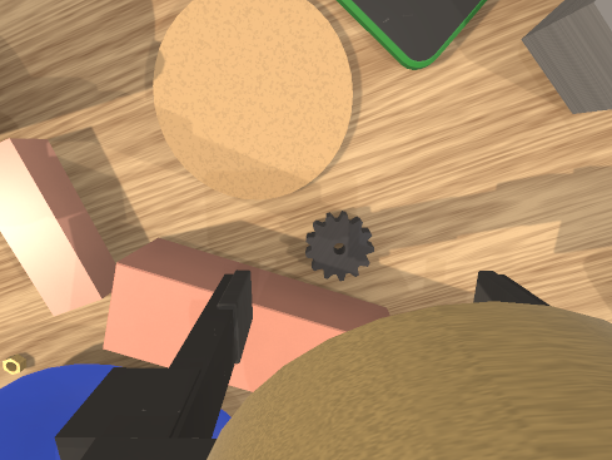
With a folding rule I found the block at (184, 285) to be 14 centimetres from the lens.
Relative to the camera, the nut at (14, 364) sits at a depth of 19.7 centimetres.
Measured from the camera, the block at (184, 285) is 14 centimetres away.
